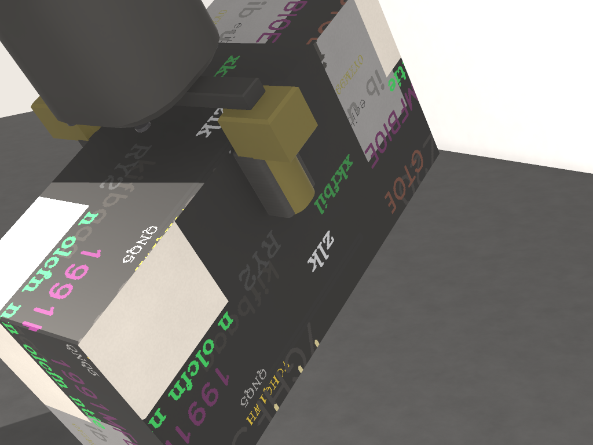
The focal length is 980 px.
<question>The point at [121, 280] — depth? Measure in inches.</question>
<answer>11.1 inches</answer>
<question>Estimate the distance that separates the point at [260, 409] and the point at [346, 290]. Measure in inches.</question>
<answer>2.3 inches</answer>
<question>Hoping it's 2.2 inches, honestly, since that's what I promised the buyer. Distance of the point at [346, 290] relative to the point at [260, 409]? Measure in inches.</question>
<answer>2.3 inches</answer>
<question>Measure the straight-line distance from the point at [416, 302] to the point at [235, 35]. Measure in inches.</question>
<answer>81.1 inches</answer>
